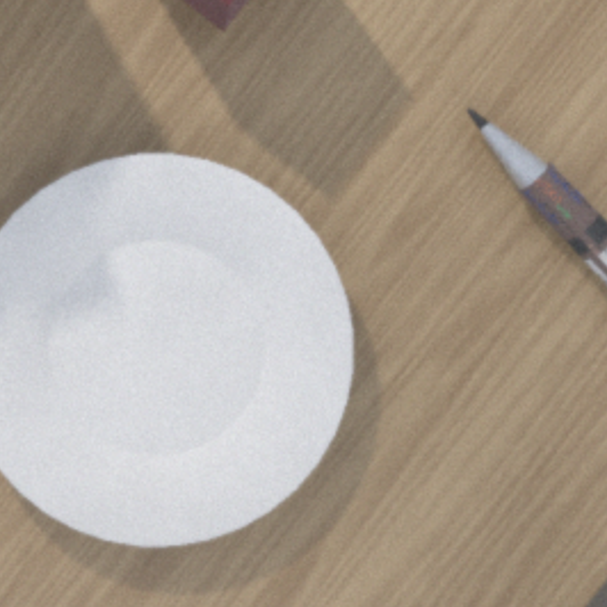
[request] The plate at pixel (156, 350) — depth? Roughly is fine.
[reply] ~39cm
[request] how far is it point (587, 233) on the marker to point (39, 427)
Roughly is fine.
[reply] ~23cm
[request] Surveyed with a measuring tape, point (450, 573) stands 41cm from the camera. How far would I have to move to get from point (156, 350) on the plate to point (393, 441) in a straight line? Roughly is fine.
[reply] ~10cm
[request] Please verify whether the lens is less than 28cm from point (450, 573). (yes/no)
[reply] No
